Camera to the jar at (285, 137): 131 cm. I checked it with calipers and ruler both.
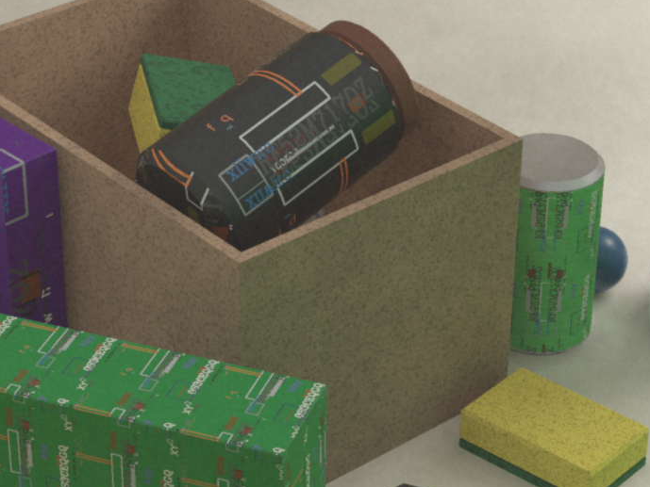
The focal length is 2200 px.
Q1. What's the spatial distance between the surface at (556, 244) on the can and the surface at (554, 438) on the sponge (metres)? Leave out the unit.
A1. 0.144

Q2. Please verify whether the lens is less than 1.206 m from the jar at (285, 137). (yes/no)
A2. no

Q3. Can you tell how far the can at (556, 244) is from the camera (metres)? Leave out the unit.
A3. 1.451

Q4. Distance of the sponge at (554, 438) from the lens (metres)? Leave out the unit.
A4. 1.374

